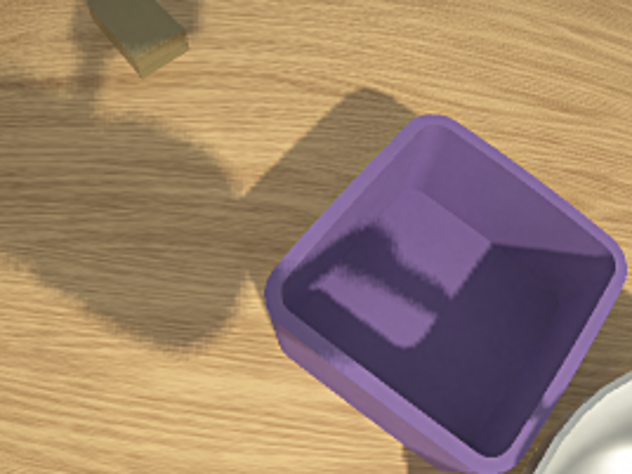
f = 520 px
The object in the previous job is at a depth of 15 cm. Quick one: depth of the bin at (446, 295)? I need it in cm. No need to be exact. approximately 23 cm
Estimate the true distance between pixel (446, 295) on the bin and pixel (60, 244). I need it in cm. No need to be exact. approximately 19 cm
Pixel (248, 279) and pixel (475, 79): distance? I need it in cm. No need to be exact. approximately 17 cm
